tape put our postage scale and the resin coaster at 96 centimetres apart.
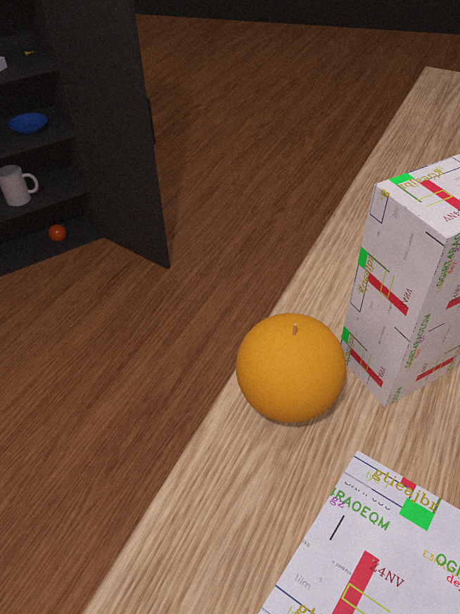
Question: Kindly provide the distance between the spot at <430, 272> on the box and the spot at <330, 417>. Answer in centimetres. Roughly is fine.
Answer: 15 centimetres

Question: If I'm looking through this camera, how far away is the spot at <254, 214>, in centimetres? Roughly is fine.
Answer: 186 centimetres

